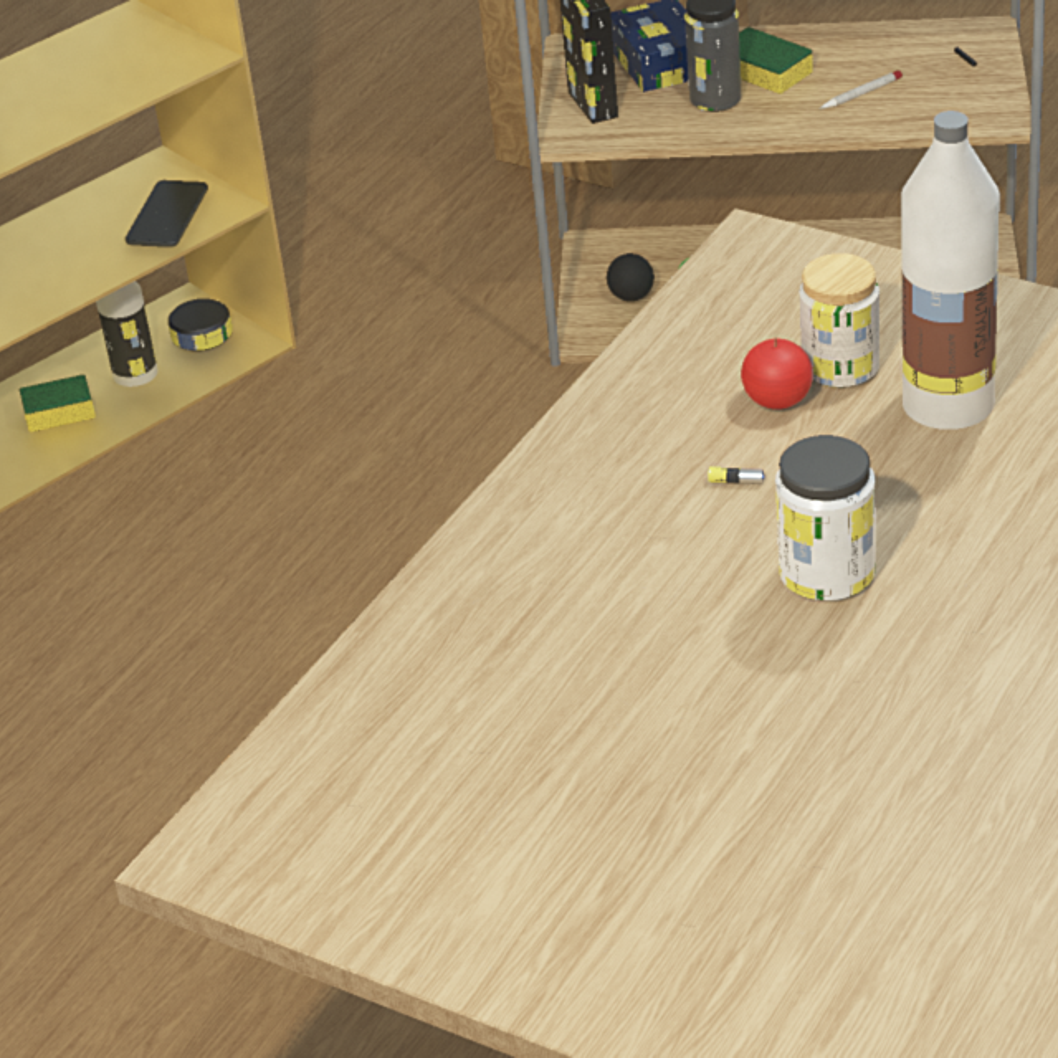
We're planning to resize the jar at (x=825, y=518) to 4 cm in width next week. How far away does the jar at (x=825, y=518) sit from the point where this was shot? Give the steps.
Actual size ≈ 8.3 cm
Edge pixels: (778, 518), (874, 516)
Apparent size = √((874 − 778)² + (518 − 516)²) = 96 px
Focal length ≈ 2850 px
Distance = focal length × actual size ÷ apparent size = 2850 × 8.3 ÷ 96 = 246.4 cm
